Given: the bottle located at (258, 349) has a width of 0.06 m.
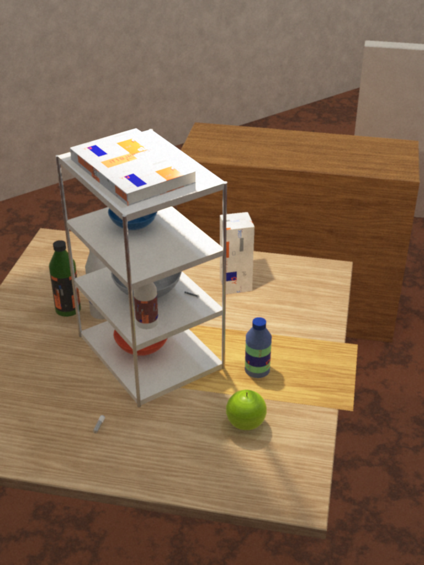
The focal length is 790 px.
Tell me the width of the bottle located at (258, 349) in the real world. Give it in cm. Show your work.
Physical size ≈ 6.0 cm (as stated)
There's nothing to calculate: the width is 6.0 cm.
